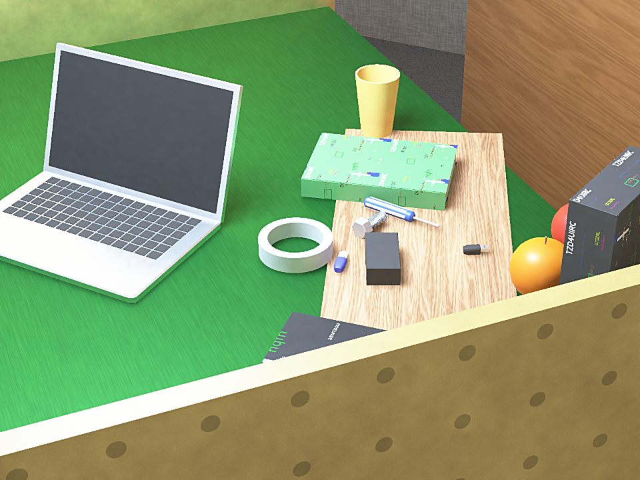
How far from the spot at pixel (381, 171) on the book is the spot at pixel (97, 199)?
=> Approximately 1.3 feet.
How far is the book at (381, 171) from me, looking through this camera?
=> Approximately 5.9 feet.
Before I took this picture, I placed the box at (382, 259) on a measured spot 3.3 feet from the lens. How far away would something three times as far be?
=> 9.9 feet.
